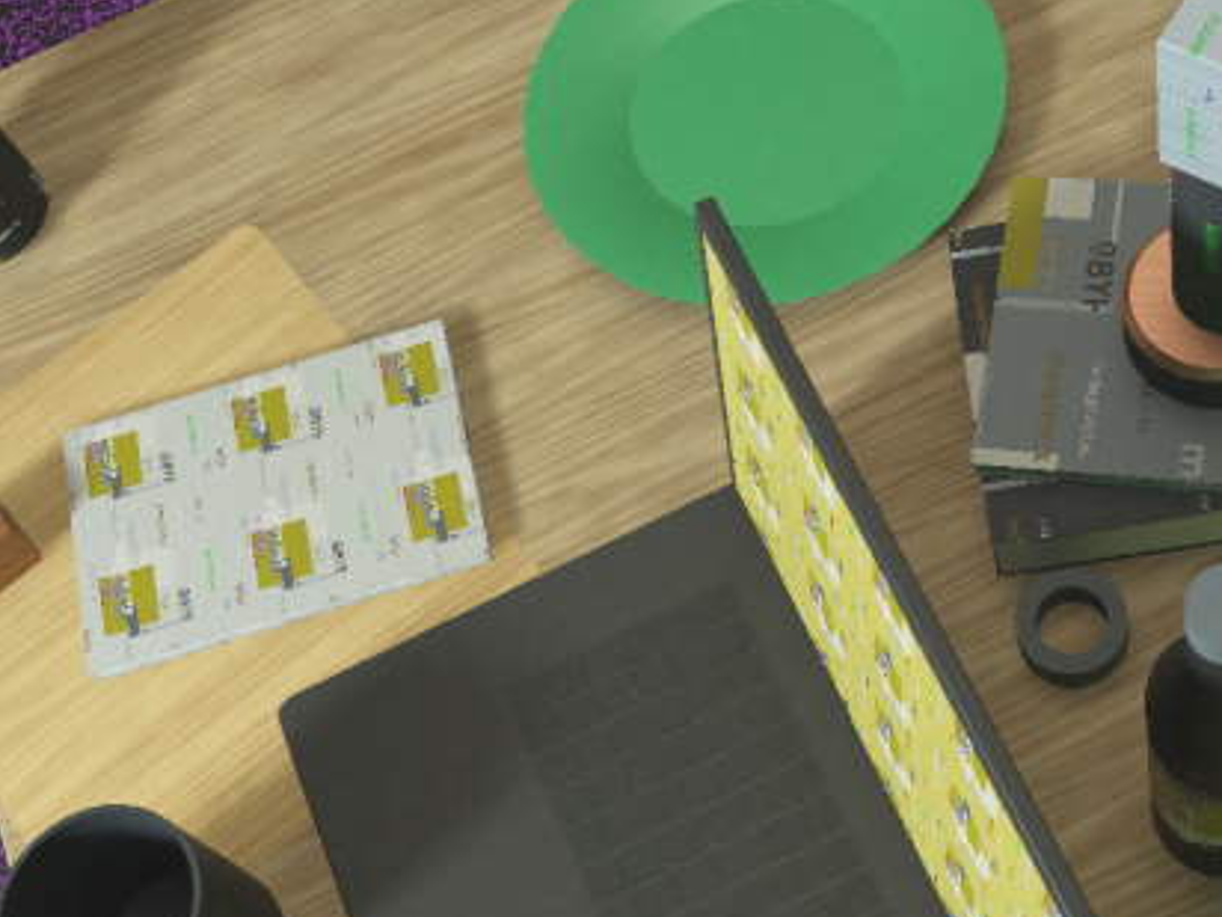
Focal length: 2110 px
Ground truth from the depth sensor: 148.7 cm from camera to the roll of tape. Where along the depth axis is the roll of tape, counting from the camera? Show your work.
Depth = 148.7 cm (as stated)
So the depth is 148.7 cm.
